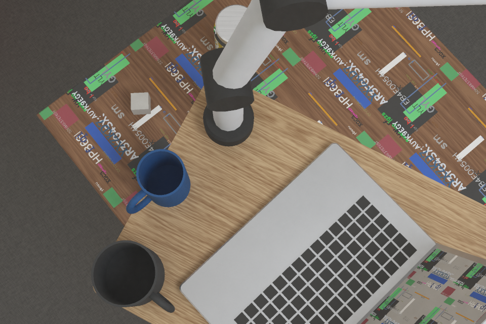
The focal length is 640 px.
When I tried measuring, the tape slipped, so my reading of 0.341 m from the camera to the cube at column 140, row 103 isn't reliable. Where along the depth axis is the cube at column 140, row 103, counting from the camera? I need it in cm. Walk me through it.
Physical span: about 2.9 cm
Opposite edges: (131, 104), (150, 103)
Apparent span = sqrt((150 - 131)^2 + (104 - 103)^2) = 19 px
Depth = focal length * physical span / apparent span = 640 * 2.9 / 19 = 97.7 cm
